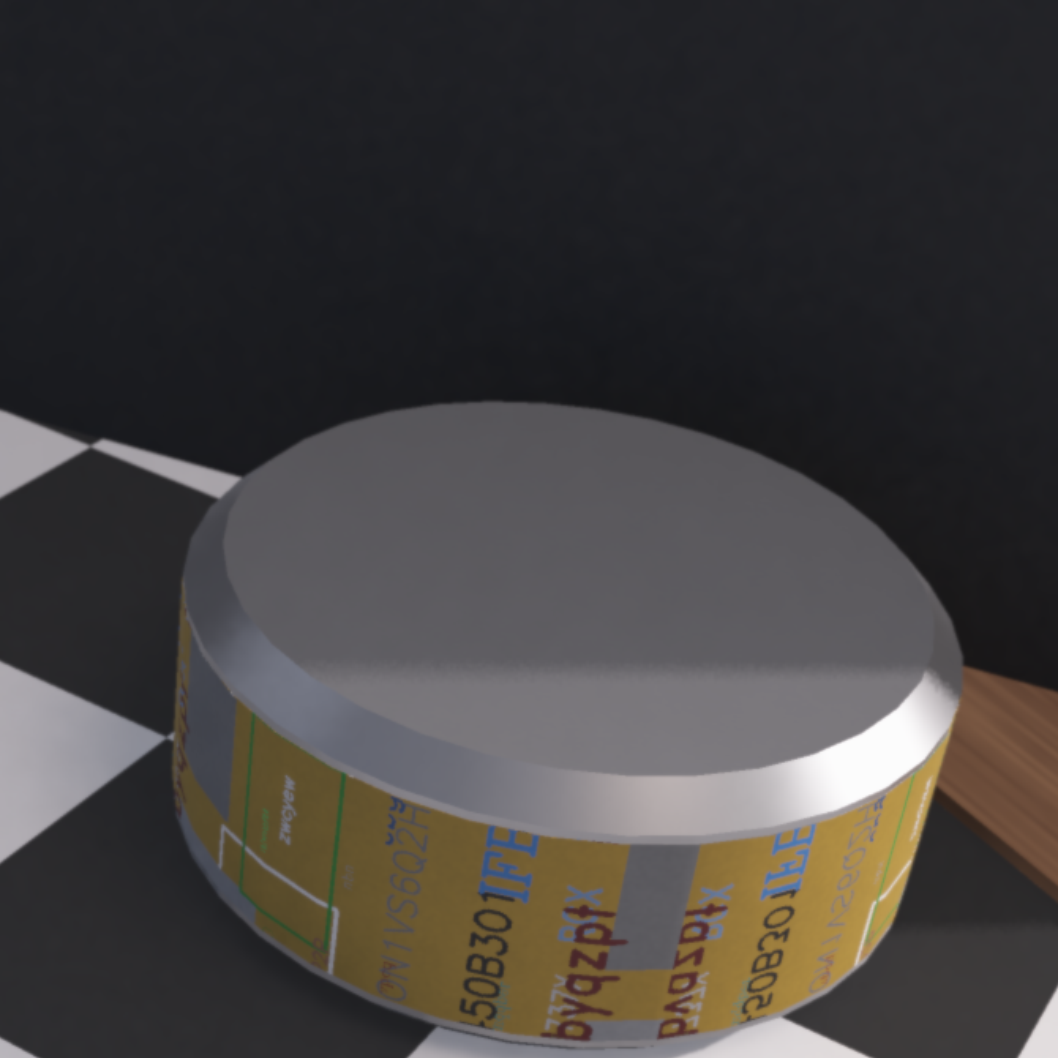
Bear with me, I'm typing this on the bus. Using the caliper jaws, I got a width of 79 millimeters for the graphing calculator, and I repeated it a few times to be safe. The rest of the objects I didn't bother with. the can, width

80 millimeters

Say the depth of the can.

213 millimeters

